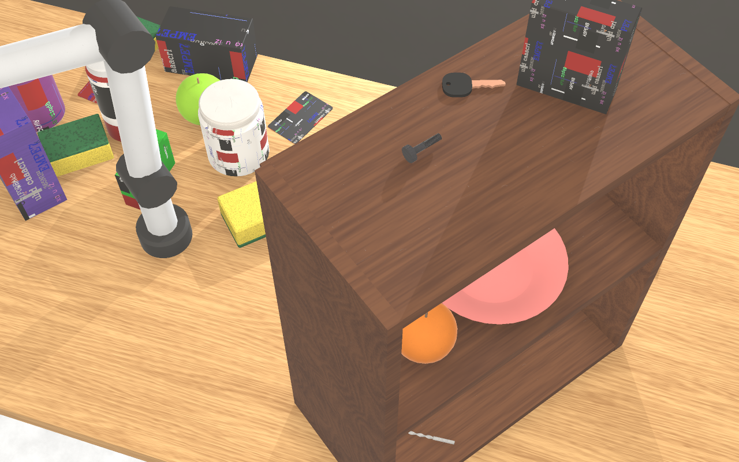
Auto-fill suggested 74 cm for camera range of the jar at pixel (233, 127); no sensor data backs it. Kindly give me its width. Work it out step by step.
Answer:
Distance ≈ 124.7 cm
Edges: (202, 133), (265, 121)
Apparent size = √((265 − 202)² + (133 − 121)²) = 64 px
Focal length ≈ 950 px
True size = distance × apparent size ÷ focal length = 124.7 × 64 ÷ 950 = 8.4 cm
